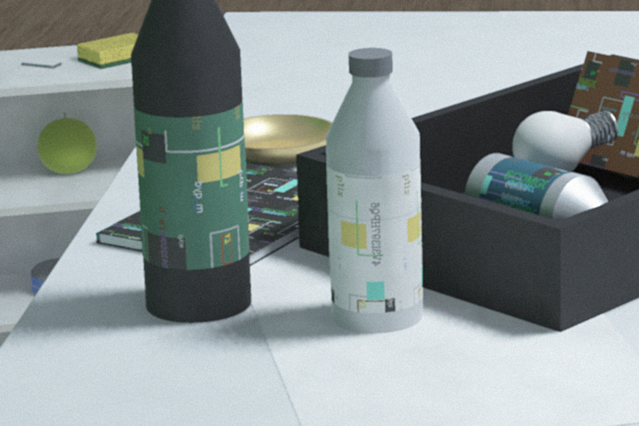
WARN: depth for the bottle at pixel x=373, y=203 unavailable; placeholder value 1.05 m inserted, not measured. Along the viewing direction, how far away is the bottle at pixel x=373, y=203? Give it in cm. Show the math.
Actual span ~ 6.3 cm
Edge pixels: (328, 192), (420, 189)
Apparent span = sqrt((420 - 328)**2 + (192 - 189)**2) = 92 px
Focal length ~ 2170 px
Distance from the camera = focal length * actual span / apparent span = 2170 * 6.3 / 92 = 148.6 cm
